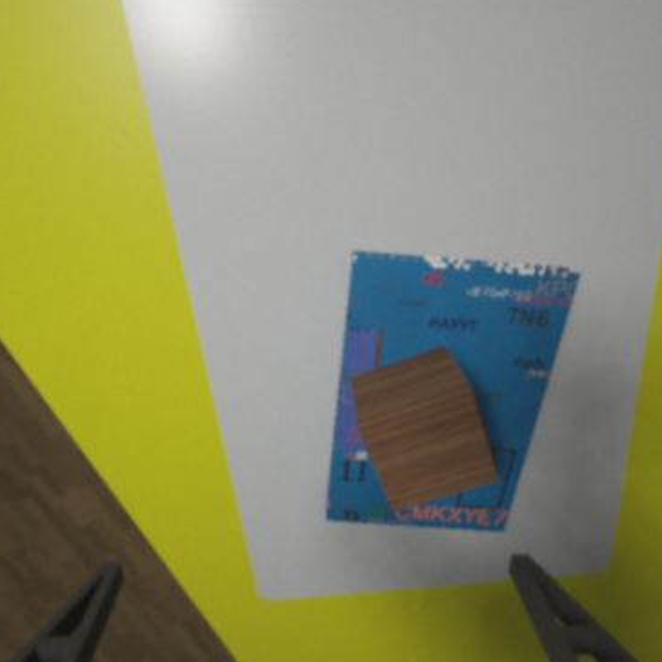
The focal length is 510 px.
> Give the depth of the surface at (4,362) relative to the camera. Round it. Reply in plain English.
112 cm.
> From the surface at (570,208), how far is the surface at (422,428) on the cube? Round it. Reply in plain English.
About 14 cm, straight-line.
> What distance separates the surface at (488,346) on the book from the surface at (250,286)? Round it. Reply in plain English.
It comes to 14 cm.
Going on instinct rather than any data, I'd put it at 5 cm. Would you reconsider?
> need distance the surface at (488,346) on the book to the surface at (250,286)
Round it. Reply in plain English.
Straight line: 14 cm.
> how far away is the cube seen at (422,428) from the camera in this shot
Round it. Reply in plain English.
24 cm or so.
